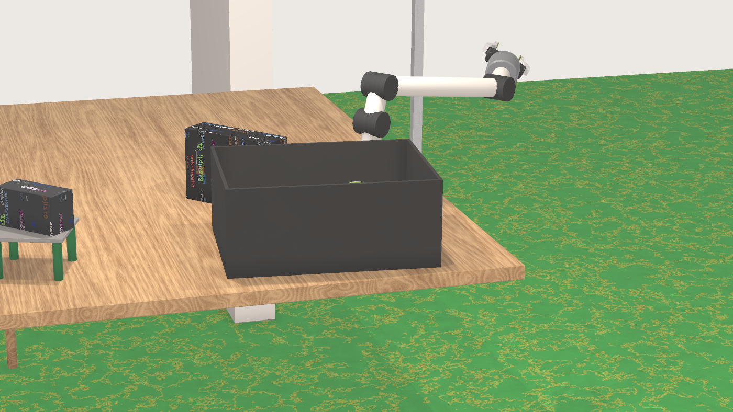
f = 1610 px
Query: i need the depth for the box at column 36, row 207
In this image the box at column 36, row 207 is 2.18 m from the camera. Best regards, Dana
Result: 2.18 m
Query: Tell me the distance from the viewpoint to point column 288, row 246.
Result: 2.21 m
